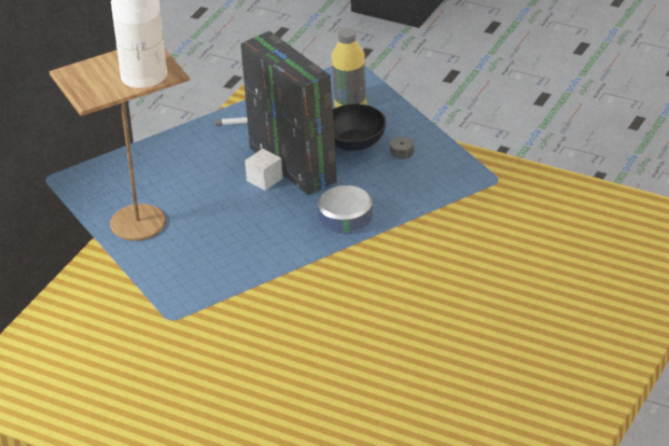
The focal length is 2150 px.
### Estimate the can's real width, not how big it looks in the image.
0.08 m

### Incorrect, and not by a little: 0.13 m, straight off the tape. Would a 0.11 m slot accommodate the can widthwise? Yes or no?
no

